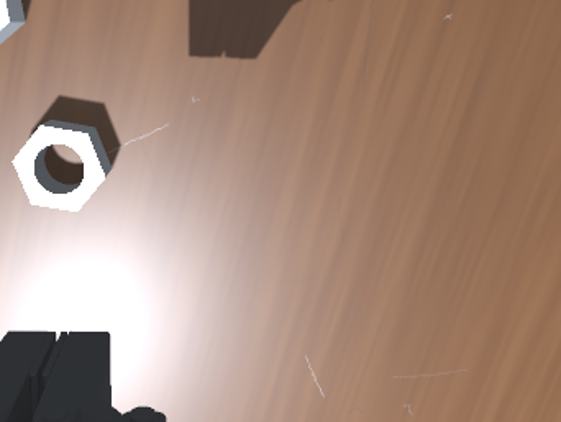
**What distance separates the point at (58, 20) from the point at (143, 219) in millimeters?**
About 88 mm, straight-line.

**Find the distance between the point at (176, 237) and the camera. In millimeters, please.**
The point at (176, 237) sits about 277 mm away.

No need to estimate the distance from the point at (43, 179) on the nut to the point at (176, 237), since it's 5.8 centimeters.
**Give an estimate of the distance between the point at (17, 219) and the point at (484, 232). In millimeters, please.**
It comes to 189 mm.

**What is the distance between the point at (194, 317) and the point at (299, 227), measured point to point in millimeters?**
Straight line: 59 mm.

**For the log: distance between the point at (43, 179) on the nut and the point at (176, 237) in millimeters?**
Straight line: 58 mm.

